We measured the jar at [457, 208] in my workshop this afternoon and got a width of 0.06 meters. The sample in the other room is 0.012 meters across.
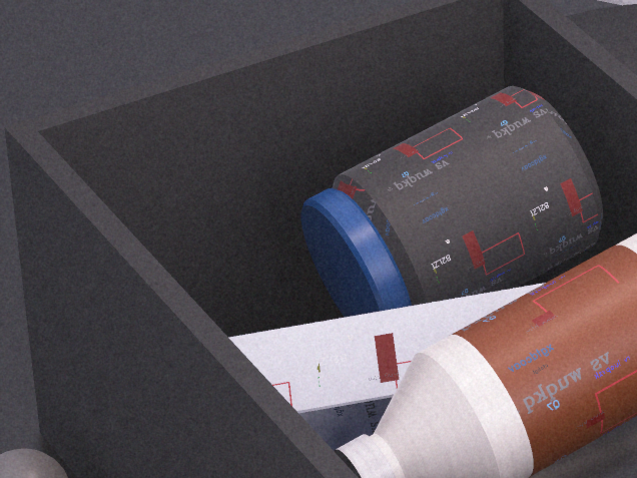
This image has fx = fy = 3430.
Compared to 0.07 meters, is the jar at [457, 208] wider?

no

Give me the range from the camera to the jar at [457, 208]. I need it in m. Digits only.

1.16

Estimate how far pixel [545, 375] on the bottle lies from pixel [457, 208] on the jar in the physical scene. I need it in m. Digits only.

0.11

